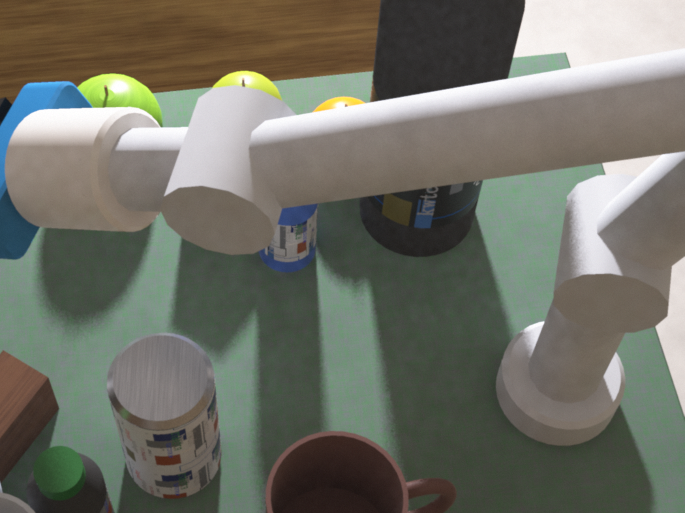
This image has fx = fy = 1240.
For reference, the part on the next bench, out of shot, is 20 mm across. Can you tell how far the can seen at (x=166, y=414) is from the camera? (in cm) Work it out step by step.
Actual span ≈ 6.4 cm
Opposite edges: (114, 420), (217, 411)
Apparent span = √((217 − 114)² + (420 − 411)²) = 103 px
Distance = focal length × actual span ÷ apparent span = 1240 × 6.4 ÷ 103 = 77.0 cm
